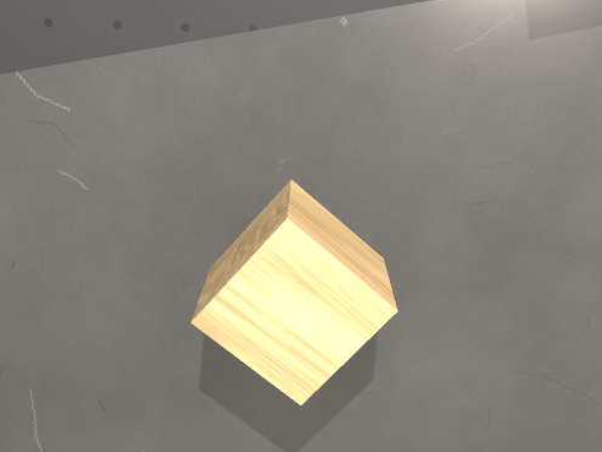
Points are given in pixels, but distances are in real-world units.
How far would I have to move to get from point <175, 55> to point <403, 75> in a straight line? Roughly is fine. 0.07m
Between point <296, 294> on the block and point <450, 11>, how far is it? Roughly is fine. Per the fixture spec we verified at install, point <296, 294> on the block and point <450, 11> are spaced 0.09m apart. 0.09m
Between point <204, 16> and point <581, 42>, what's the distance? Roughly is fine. 0.11m
